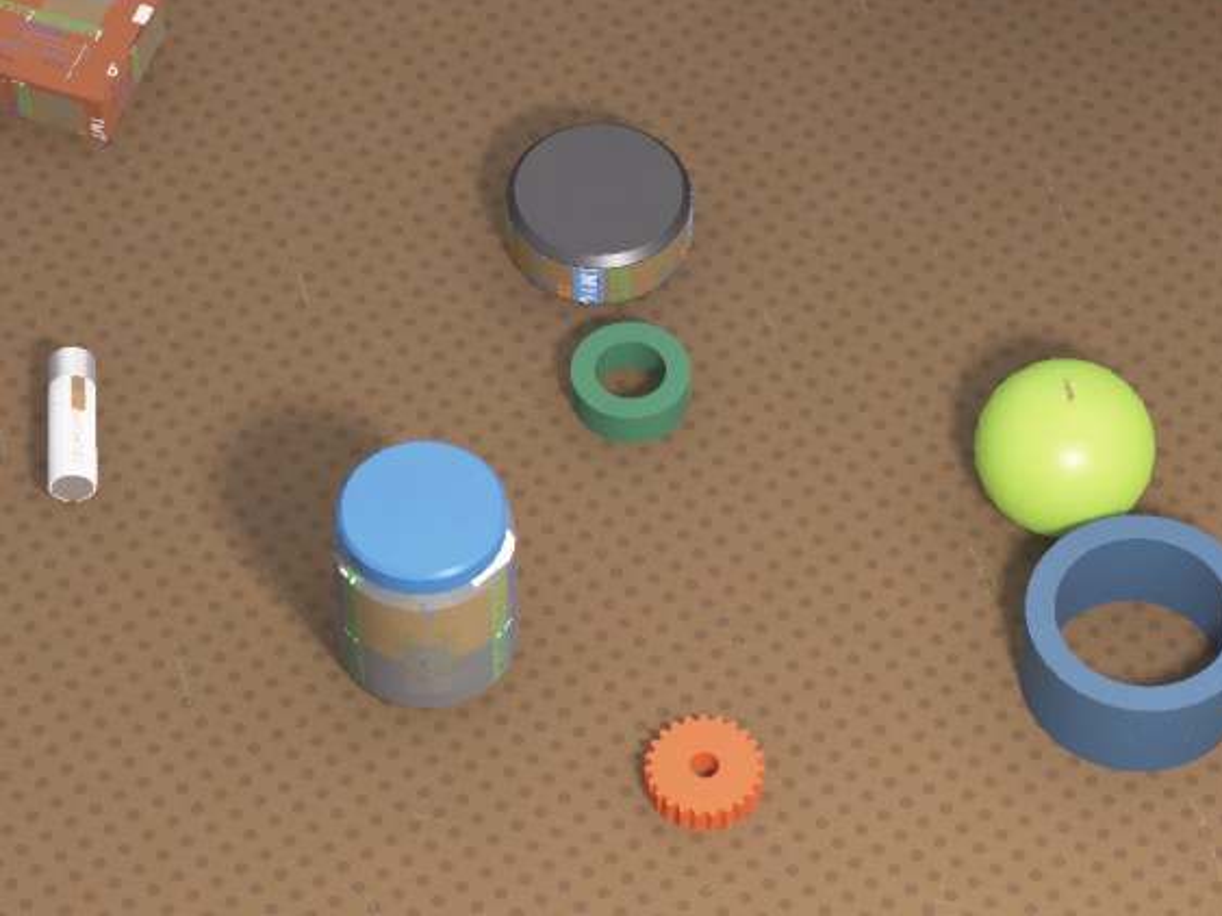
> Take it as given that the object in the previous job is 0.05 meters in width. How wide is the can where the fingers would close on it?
0.08 meters
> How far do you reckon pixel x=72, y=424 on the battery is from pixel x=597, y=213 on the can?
0.26 meters
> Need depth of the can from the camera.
2.23 meters
